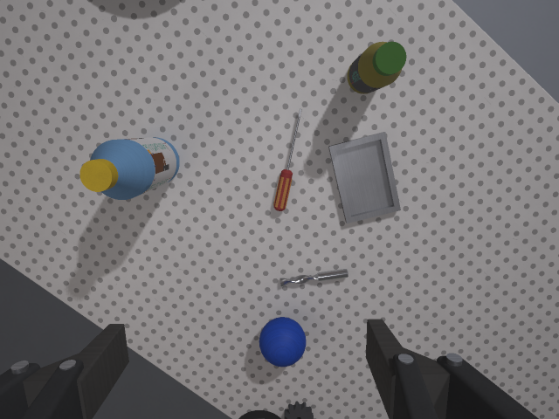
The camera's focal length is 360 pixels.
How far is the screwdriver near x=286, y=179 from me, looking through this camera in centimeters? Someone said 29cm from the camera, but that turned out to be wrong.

48.6 cm

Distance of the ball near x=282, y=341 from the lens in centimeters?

48.7 cm

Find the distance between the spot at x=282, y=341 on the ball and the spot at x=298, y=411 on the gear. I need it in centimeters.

16.3 cm

